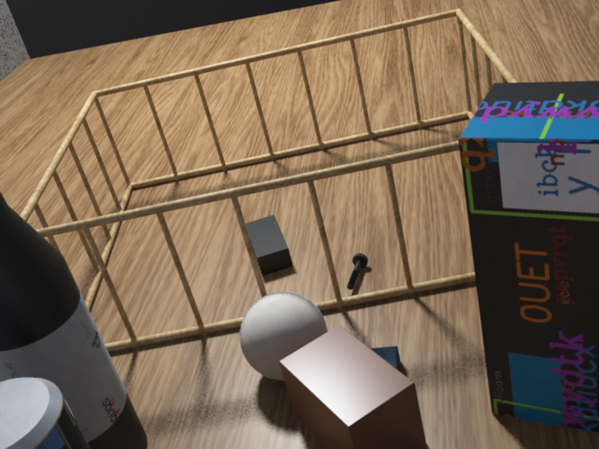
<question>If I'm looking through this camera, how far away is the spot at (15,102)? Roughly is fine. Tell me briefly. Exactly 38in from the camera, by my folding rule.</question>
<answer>That's 38in.</answer>
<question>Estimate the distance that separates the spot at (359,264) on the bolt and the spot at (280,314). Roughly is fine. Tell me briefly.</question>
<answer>It comes to 4in.</answer>
